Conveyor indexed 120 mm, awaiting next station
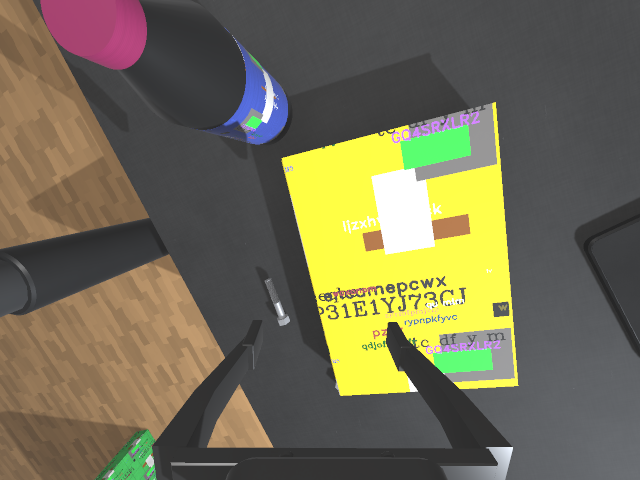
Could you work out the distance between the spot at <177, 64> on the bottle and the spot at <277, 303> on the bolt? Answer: 229 mm.
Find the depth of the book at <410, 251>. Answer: 230 mm.
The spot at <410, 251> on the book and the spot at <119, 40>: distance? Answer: 218 mm.
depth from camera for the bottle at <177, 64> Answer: 117 mm.
